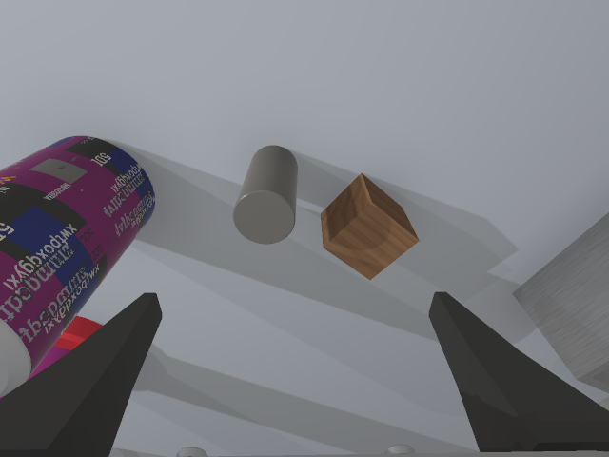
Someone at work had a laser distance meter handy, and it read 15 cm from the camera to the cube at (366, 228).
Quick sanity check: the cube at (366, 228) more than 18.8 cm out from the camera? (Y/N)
N

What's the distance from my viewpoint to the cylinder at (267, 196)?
Depth: 12 cm.

